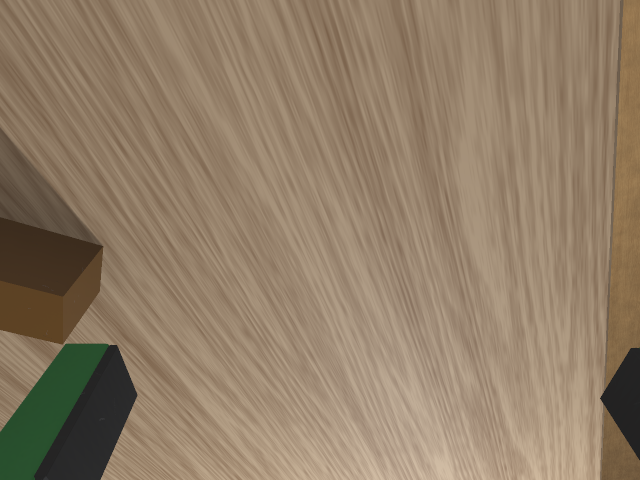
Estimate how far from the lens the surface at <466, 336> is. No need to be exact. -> 8 inches, roughly.
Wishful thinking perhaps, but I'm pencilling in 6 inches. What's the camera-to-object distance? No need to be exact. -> Close to 8 inches.
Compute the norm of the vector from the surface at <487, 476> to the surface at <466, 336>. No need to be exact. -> They're about 5 inches apart.
